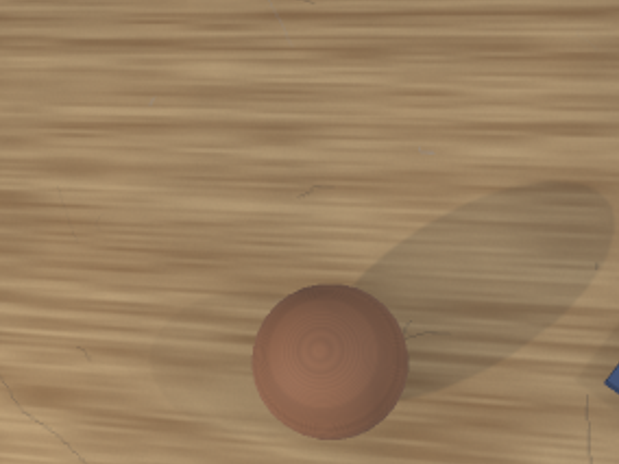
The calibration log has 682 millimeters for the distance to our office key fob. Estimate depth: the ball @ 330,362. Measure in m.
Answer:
About 0.242 m
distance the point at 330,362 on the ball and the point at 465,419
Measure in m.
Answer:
About 0.055 m
